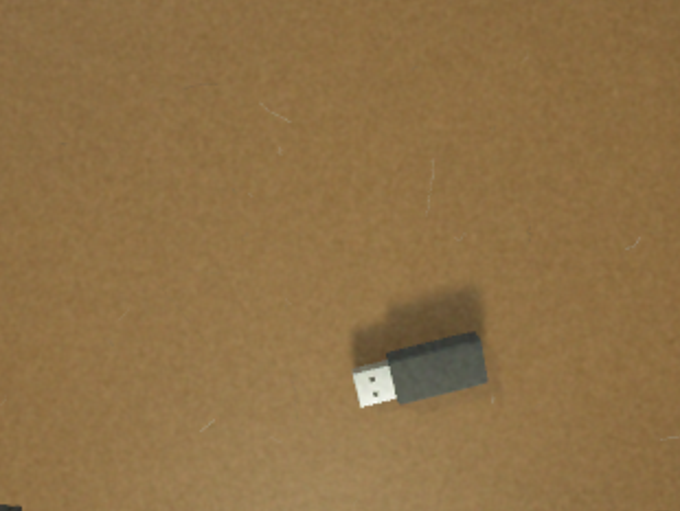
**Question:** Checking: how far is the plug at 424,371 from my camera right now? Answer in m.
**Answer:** 0.187 m

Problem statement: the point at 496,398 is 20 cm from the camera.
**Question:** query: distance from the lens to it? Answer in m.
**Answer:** 0.2 m

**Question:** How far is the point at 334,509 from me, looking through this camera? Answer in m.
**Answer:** 0.206 m

